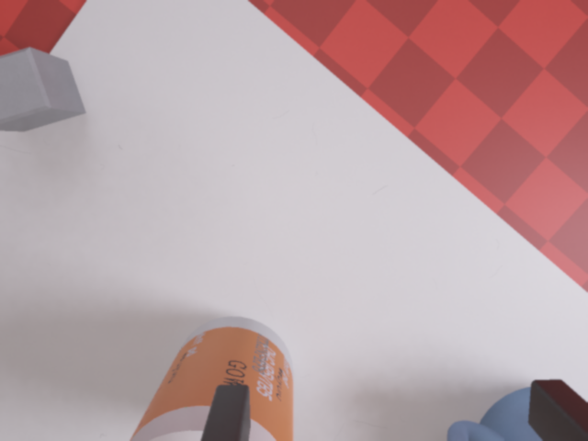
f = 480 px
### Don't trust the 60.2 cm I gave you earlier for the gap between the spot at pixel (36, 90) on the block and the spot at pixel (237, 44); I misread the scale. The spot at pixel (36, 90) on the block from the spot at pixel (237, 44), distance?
9.4 cm

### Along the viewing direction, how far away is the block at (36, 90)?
20.3 cm

